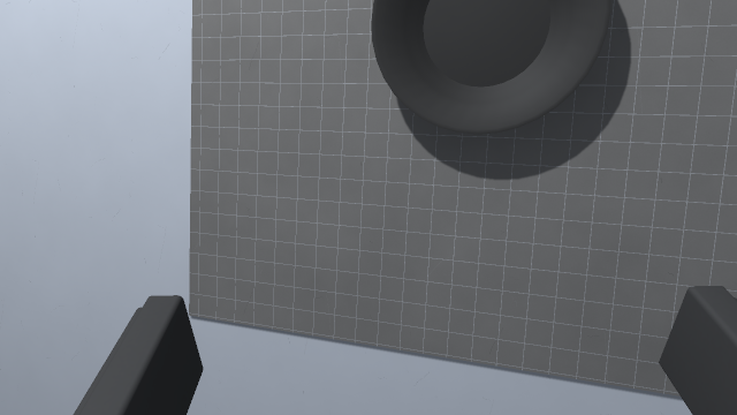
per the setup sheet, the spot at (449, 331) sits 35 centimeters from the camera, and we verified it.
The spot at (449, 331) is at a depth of 35 centimeters.
